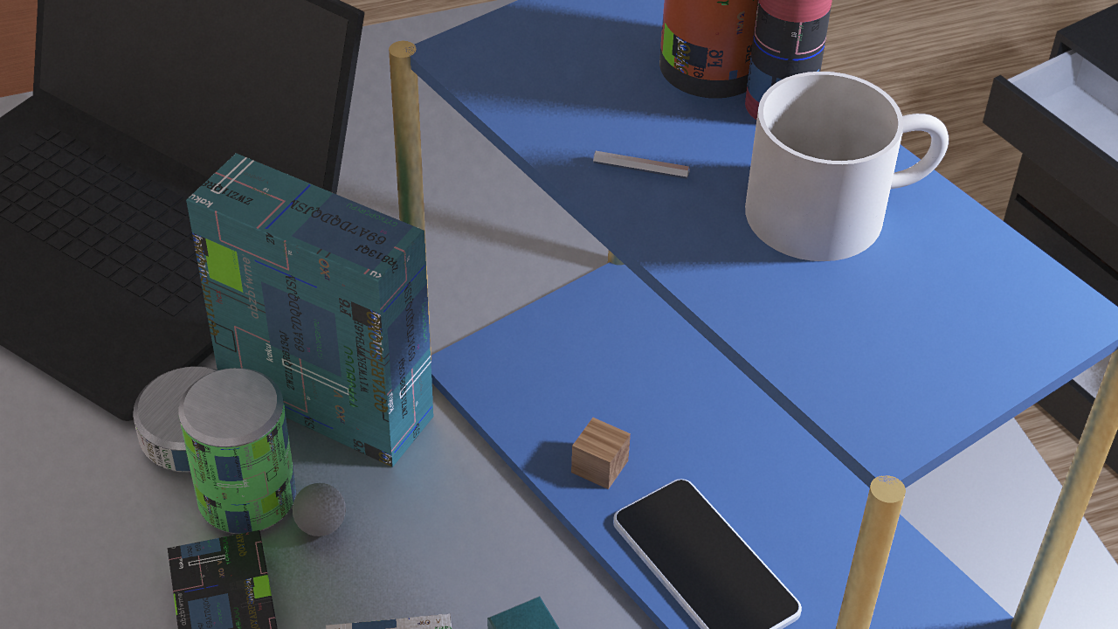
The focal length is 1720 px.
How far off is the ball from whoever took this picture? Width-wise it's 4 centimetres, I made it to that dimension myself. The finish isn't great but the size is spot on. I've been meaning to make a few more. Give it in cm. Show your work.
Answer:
Real size = 4.0 cm (given)
Opposite edges: (293, 509), (345, 509)
Size in the image = 345 - 293 = 52 px
Distance from the camera = focal length × real size / size in the image = 1720 × 4.0 / 52 = 132.3 cm
